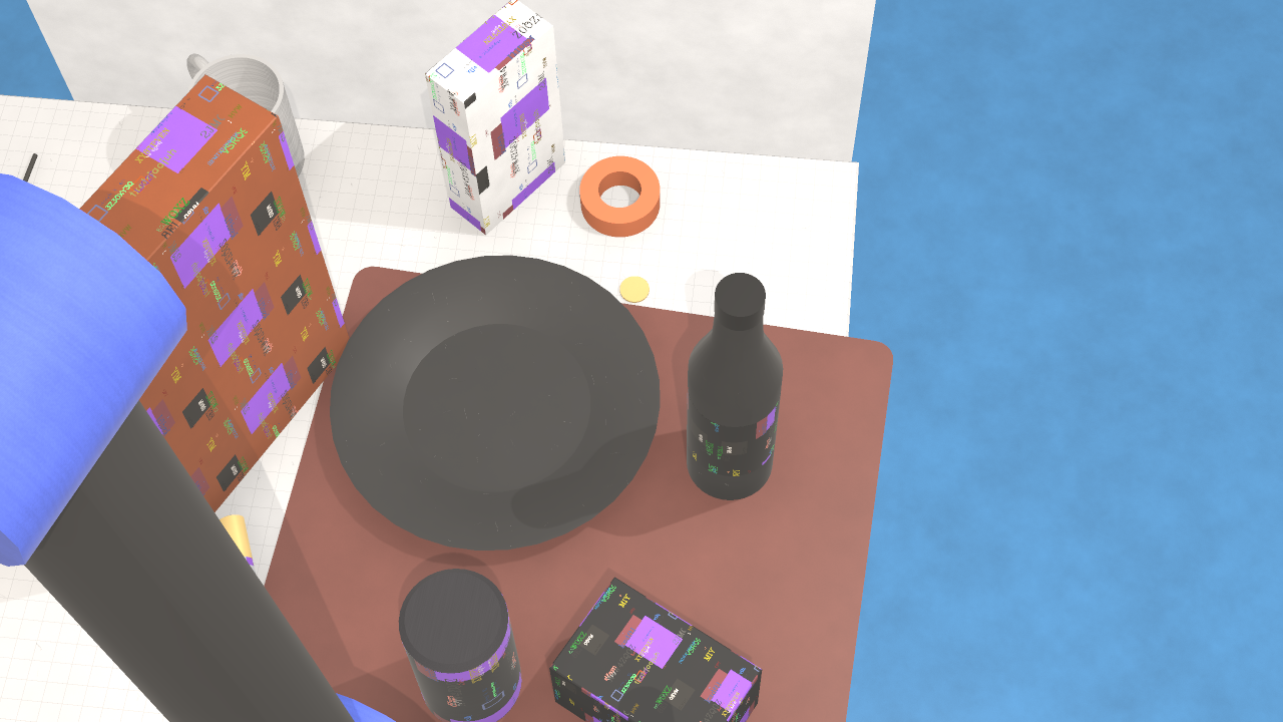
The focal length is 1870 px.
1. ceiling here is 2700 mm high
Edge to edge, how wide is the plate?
230 mm
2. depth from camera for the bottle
1155 mm
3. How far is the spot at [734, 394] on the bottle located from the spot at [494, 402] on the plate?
230 mm
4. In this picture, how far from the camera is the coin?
1365 mm
